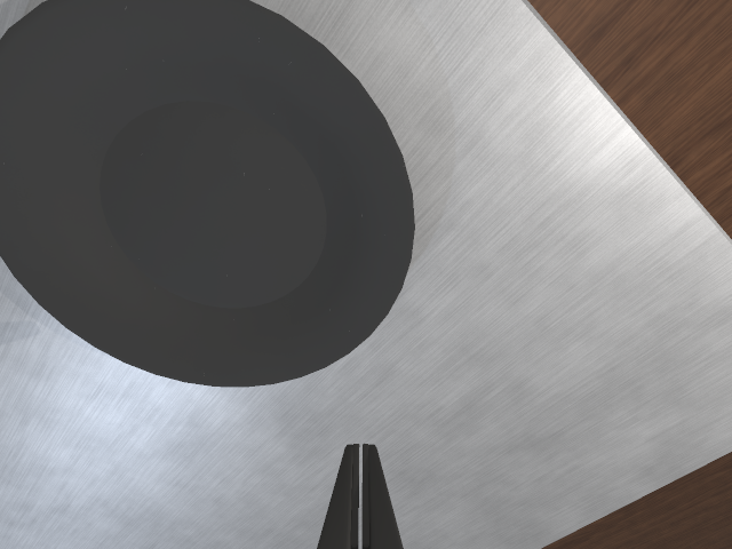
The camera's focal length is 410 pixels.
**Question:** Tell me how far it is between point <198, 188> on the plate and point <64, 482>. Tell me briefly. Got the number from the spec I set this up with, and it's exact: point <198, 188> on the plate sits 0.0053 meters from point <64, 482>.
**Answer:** I think there's been a mix-up: it looks like 0.283 meters, not 0.0053 meters.

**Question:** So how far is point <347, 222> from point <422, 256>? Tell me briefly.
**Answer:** I'd say 0.047 meters.

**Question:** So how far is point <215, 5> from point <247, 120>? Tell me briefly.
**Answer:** About 0.046 meters apart.

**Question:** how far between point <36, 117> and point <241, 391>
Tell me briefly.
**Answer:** ~0.183 meters

